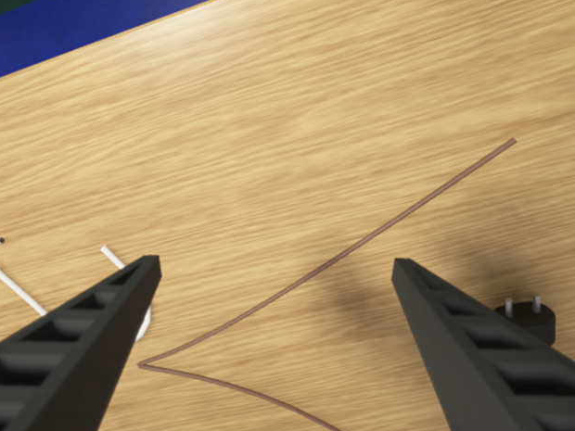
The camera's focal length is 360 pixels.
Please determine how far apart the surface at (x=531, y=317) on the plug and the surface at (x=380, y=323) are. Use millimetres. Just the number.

105

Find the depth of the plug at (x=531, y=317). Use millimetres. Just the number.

268

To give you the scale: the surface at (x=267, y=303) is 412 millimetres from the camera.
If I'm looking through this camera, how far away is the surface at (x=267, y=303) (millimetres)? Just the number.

412

